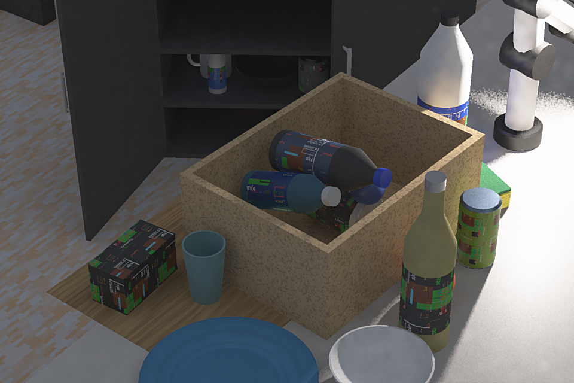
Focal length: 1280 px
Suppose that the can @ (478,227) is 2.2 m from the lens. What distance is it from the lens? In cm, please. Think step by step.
Depth: about 220.0 cm (given)
No estimate is needed, so the answer is 220.0 cm.
